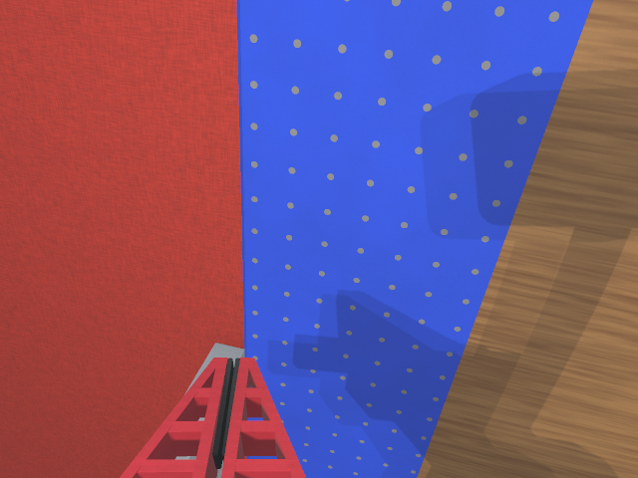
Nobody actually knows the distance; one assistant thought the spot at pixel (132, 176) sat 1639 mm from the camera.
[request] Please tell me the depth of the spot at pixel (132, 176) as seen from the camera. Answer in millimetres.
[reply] About 1366 mm.
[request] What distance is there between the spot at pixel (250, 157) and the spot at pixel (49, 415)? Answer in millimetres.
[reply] About 2509 mm.
